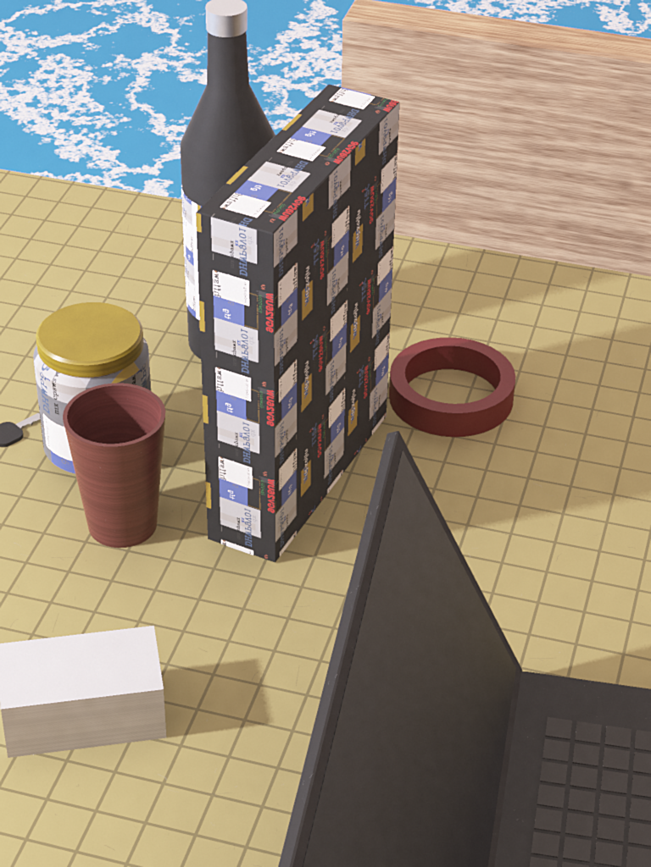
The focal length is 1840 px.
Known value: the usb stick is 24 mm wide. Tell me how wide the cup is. 61 mm
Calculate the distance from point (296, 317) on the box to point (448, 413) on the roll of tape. 240 mm
